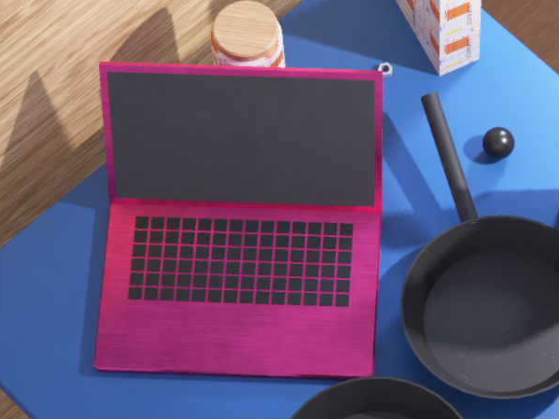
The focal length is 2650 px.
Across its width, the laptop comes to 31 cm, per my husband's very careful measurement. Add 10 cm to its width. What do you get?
41 cm
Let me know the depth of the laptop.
approx. 299 cm
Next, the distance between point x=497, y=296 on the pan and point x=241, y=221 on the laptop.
approx. 30 cm
